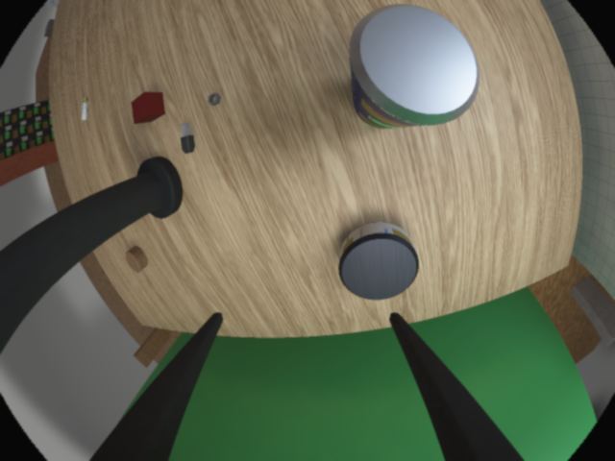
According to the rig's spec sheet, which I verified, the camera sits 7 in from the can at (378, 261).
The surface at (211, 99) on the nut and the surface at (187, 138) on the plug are 2 in apart.
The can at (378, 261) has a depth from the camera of 7 in.
